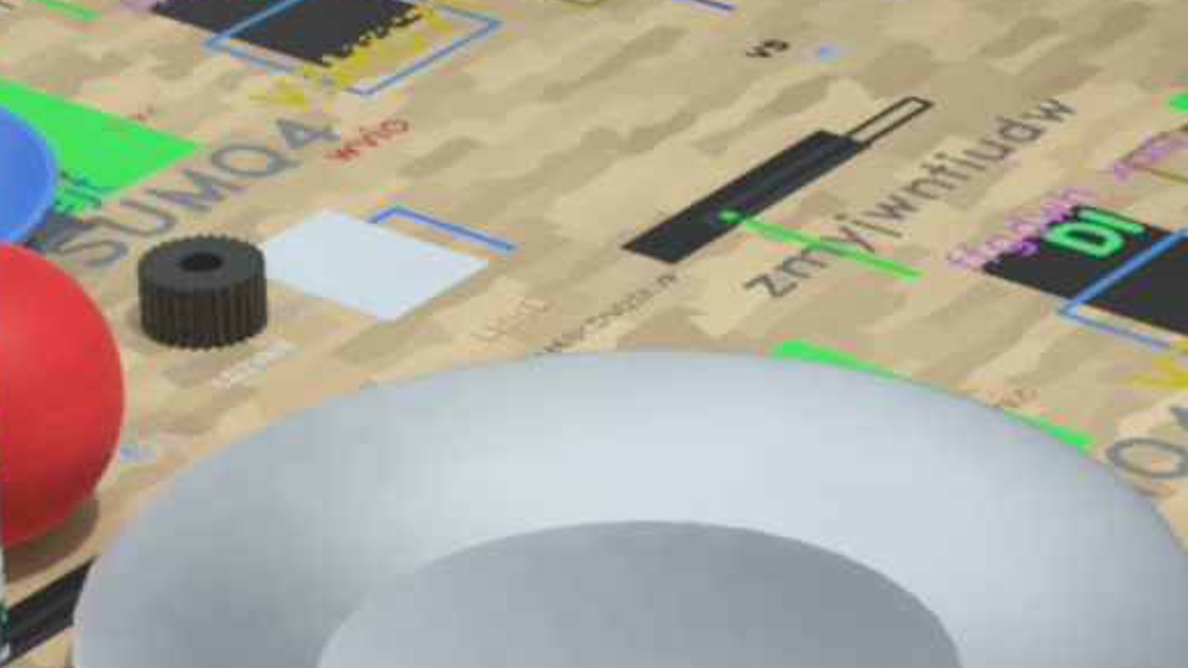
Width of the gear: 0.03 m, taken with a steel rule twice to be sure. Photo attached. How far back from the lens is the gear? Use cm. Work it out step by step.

Actual size ≈ 3.0 cm (your figure)
Edges: (138, 297), (265, 288)
Size in the image = √((265 - 138)² + (297 - 288)²) = 127 px
Focal length ≈ 5530 px
Depth = focal length × actual size / size in the image = 5530 × 3.0 / 127 = 130.6 cm
